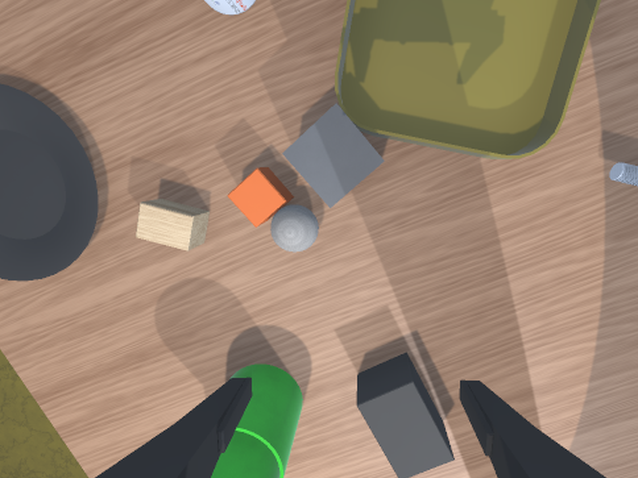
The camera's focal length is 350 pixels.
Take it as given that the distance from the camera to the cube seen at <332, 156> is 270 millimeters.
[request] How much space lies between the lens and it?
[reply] 270 millimeters.
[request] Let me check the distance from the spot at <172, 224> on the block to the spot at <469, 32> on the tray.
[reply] 306 millimeters.
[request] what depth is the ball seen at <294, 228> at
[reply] 301 millimeters.
